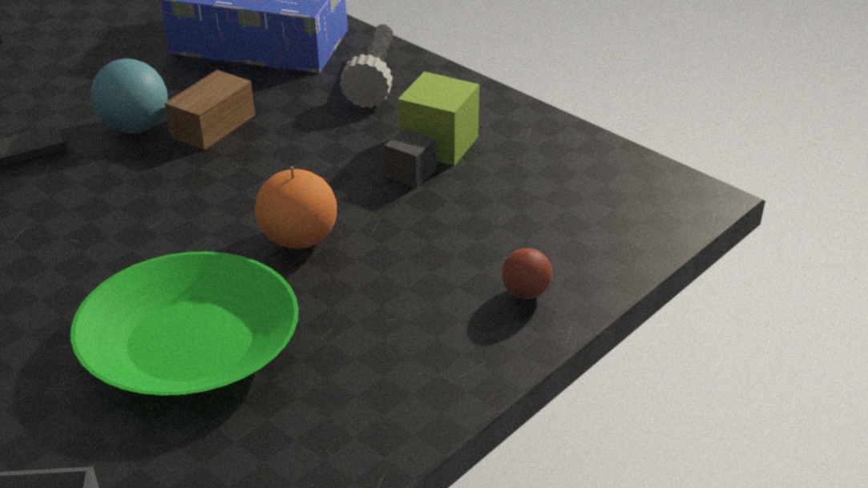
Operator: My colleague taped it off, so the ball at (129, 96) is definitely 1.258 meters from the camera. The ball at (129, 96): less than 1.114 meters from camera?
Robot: No
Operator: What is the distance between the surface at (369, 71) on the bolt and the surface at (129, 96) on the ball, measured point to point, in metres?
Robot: Straight line: 0.267 meters.
